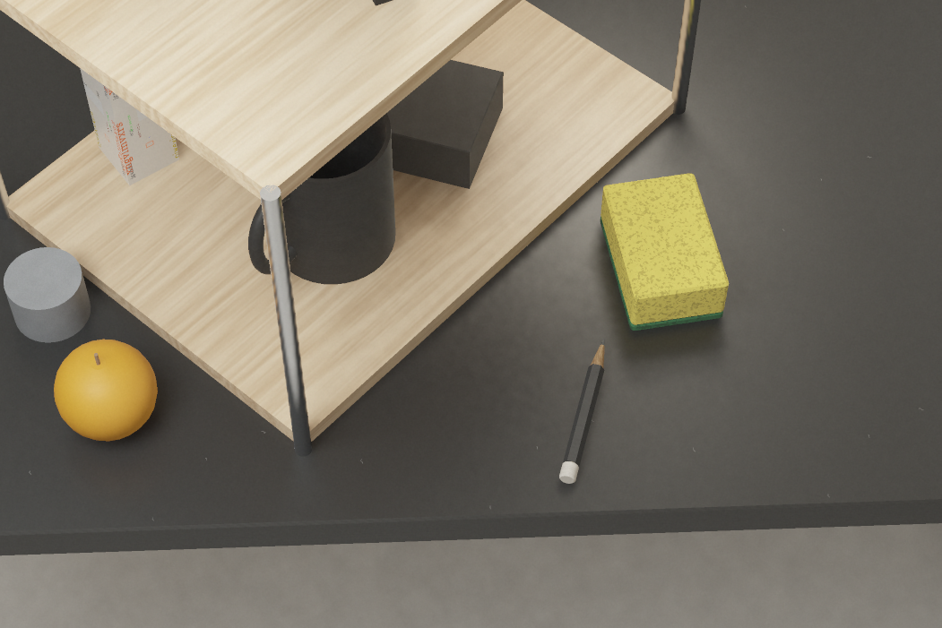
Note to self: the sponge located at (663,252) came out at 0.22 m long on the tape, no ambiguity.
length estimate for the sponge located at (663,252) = 0.22 m
